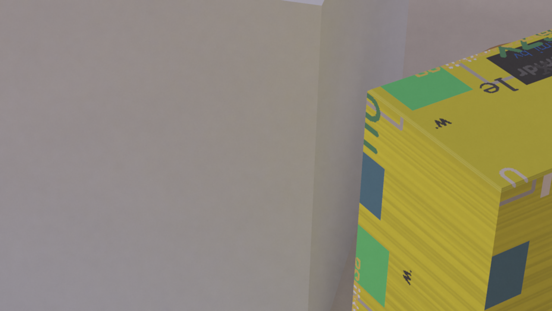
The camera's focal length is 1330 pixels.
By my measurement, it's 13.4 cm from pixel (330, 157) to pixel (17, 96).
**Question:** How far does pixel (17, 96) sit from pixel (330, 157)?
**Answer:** 13.4 cm

